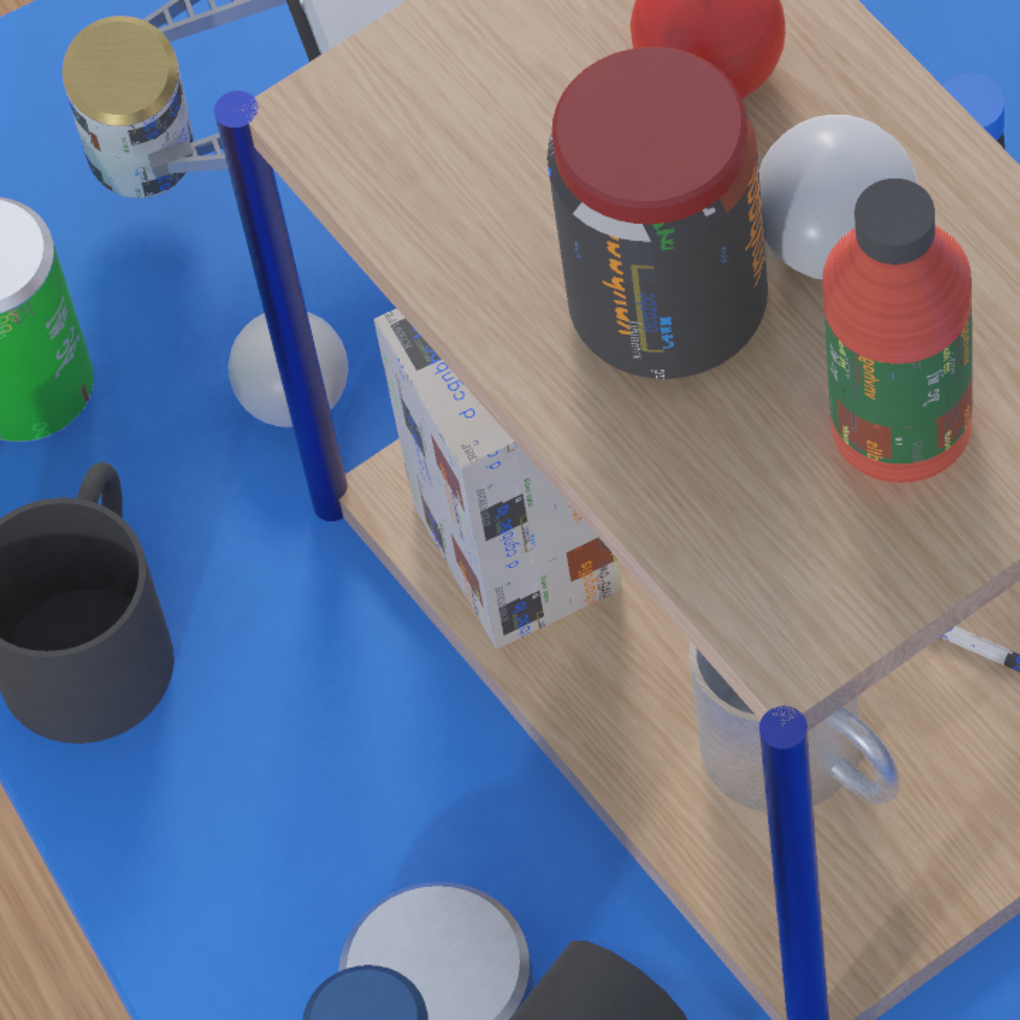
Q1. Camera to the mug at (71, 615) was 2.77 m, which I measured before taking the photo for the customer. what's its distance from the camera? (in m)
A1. 2.77 m.

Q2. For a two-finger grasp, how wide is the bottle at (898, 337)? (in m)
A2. 0.07 m.

